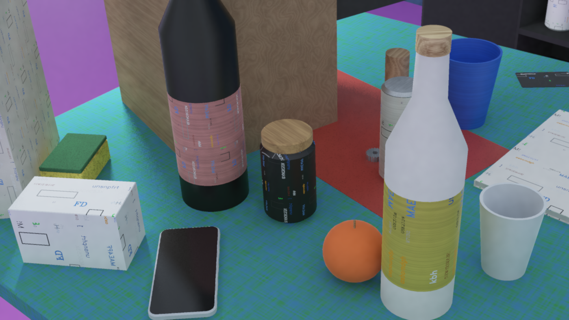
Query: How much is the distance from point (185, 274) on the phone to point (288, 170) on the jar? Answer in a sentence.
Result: As the crow flies, point (185, 274) on the phone to point (288, 170) on the jar is 0.166 m.
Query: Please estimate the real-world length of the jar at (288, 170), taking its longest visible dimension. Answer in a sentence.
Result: The overall length of the jar at (288, 170) works out to 0.126 m.
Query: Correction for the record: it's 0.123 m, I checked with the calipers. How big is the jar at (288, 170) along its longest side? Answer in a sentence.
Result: The overall length of the jar at (288, 170) works out to 0.123 m.
